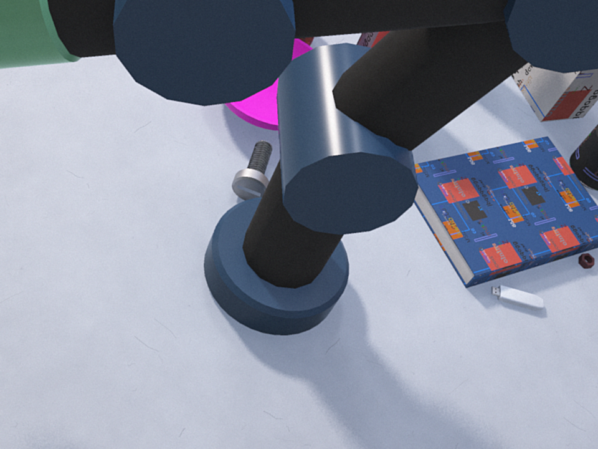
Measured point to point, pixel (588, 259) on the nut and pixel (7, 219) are 52 cm apart.
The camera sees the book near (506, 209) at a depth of 81 cm.
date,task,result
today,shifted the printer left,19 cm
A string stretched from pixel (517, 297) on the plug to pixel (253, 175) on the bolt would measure 25 cm.
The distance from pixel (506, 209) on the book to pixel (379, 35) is 20 cm.
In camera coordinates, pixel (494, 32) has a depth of 47 cm.
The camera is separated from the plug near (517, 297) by 77 cm.
